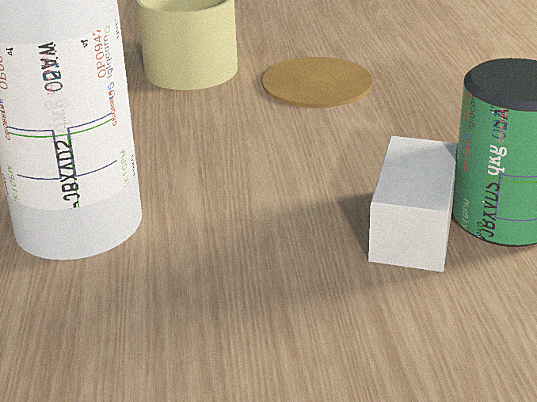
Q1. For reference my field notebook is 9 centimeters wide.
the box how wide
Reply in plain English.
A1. Maybe 5 centimeters.

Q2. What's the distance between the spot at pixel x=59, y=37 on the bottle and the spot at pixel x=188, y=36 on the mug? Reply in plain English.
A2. Looks like 27.3 centimeters.

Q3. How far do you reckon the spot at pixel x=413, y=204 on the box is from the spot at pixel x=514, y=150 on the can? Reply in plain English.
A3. Straight line: 7.2 centimeters.

